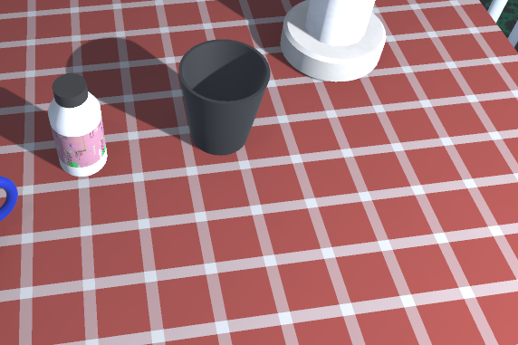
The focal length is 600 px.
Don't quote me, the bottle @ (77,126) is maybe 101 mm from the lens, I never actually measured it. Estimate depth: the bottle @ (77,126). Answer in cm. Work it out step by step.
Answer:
Real span: about 4.6 cm
Edge pixels: (52, 131), (102, 118)
Apparent span = sqrt((102 - 52)^2 + (131 - 118)^2) = 52 px
Distance = focal length * real span / apparent span = 600 * 4.6 / 52 = 53.1 cm
